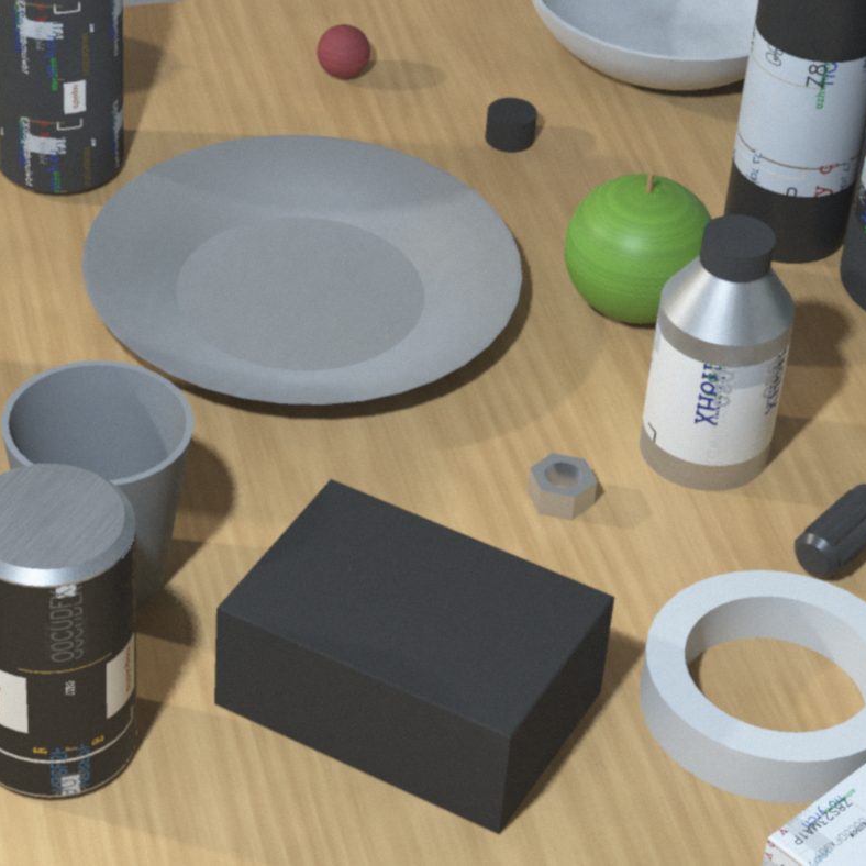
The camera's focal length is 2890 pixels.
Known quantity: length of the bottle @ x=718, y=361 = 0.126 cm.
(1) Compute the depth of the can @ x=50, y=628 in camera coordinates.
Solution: 1.059 m
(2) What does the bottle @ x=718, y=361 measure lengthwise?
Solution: I think there's been a mix-up: it looks like 0.126 m, not 0.126 cm.
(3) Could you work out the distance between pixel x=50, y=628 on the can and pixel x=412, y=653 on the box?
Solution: 0.146 m
